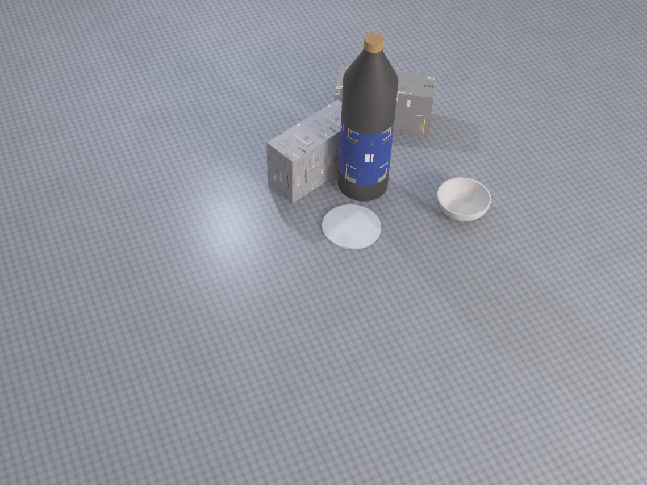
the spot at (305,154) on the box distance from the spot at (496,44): 0.6 m
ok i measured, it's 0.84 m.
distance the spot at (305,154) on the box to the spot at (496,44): 0.84 m
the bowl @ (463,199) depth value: 2.35 m
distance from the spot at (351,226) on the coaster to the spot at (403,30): 0.81 m
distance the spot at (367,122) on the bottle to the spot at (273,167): 0.28 m
